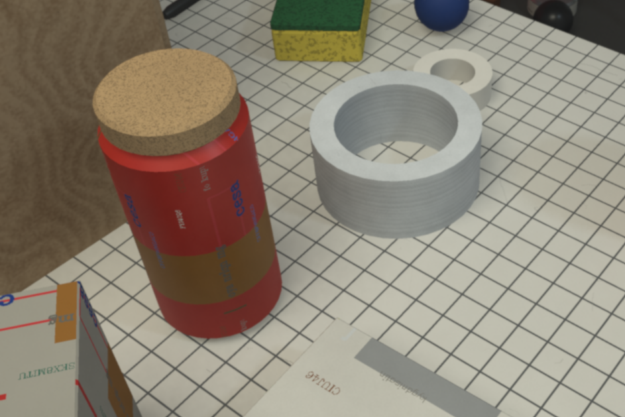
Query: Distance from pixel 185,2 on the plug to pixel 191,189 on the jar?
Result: 35.8 cm
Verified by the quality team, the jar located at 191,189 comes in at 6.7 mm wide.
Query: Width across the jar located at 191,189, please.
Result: That 6.7 mm doesn't fit this picture. I'd estimate 6.7 cm.
